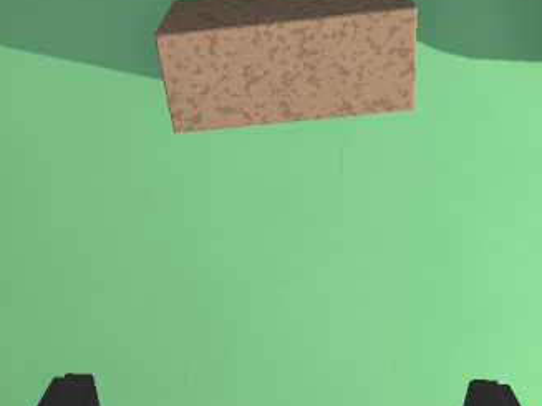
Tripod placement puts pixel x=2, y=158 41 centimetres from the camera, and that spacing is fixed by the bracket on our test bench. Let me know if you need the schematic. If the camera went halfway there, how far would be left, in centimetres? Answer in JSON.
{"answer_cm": 20.5}
